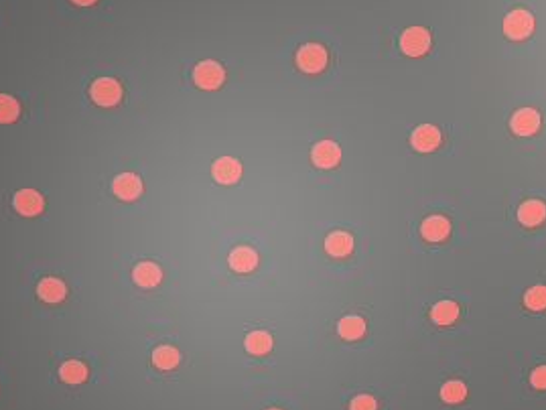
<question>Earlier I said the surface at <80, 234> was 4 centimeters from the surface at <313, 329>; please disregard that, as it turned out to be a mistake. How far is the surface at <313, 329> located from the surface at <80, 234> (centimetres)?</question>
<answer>5.3 centimeters</answer>
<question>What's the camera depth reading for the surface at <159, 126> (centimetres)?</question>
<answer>20.2 centimeters</answer>
